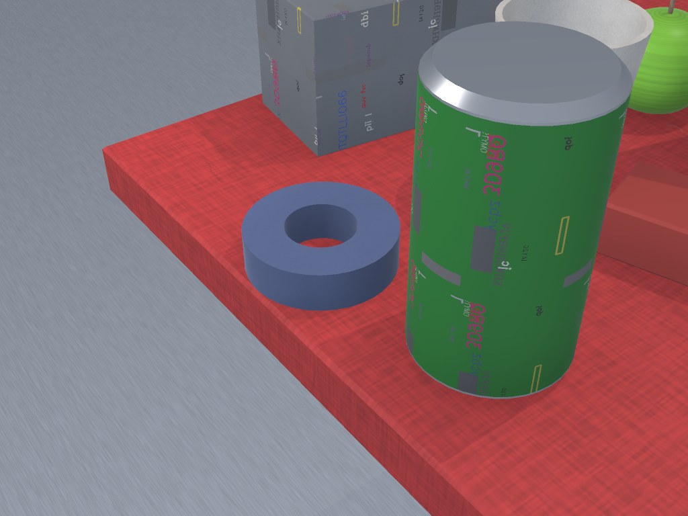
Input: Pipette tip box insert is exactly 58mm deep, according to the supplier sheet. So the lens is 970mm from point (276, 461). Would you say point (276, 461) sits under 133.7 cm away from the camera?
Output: yes
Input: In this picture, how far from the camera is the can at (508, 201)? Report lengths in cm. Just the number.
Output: 19.3
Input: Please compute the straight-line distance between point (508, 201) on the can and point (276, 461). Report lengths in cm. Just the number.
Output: 82
